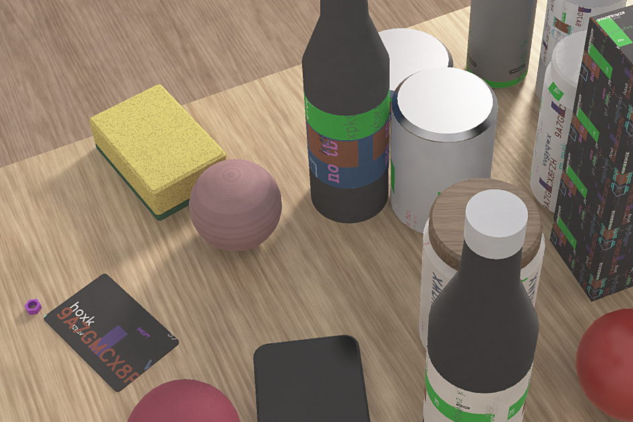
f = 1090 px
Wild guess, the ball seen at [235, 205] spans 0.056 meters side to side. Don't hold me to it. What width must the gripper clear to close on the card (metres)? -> 0.053 meters
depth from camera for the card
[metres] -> 0.749 meters
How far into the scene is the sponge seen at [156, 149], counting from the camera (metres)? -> 0.825 meters
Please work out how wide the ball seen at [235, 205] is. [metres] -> 0.065 meters
